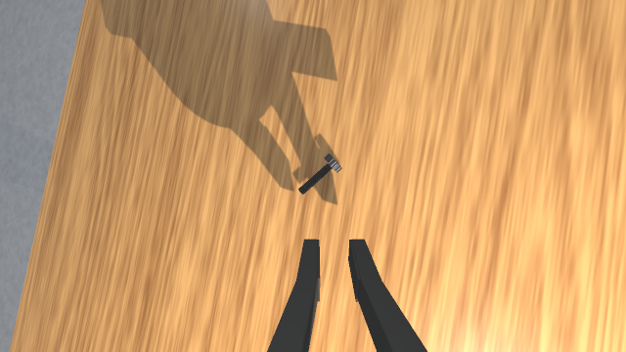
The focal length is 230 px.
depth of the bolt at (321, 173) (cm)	16.4
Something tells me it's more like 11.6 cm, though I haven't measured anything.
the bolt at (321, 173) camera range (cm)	16.4
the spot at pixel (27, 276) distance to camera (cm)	25.4
